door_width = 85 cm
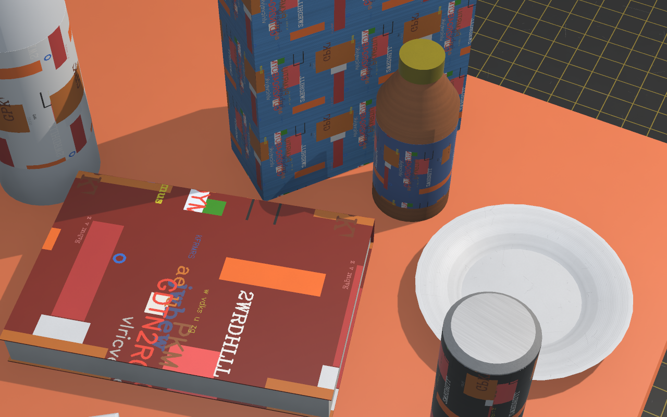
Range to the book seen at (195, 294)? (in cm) 74.5 cm
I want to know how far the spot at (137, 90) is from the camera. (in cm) 90.6 cm
